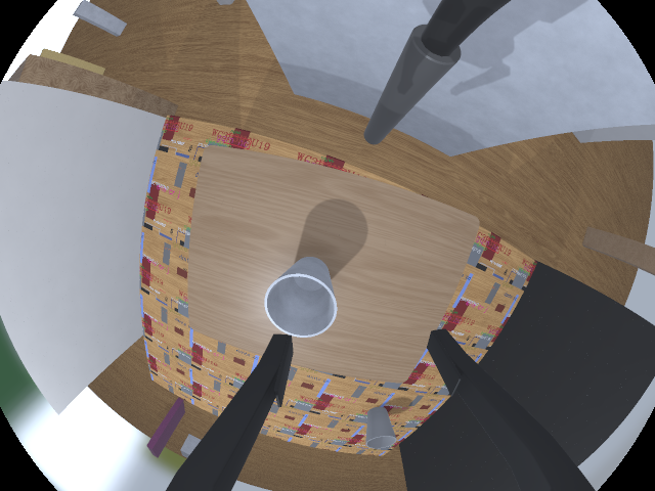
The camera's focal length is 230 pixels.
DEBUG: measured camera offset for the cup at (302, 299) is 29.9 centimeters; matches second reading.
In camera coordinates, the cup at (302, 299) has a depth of 29.9 centimeters.
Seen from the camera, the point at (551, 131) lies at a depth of 28.4 centimeters.
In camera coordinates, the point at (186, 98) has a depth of 81.9 centimeters.
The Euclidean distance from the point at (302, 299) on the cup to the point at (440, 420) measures 53.9 centimeters.
